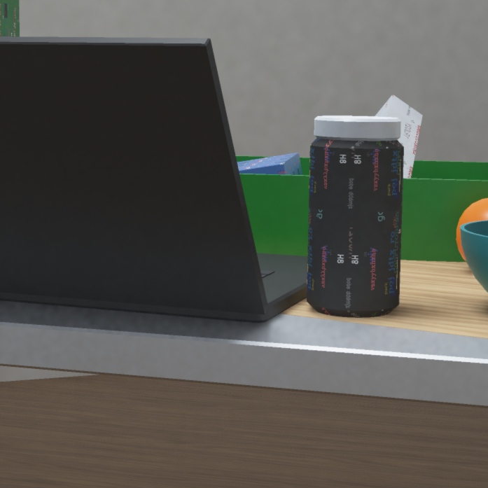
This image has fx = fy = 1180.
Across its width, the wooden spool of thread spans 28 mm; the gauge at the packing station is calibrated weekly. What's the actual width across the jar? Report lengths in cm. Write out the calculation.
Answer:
Depth ≈ 81.8 cm
Edge pixels: (309, 215), (401, 217)
Size in the image = sqrt((401 - 309)^2 + (217 - 215)^2) = 92 px
Real size = depth * size in the image / focal length = 81.8 * 92 / 1180 = 6.4 cm
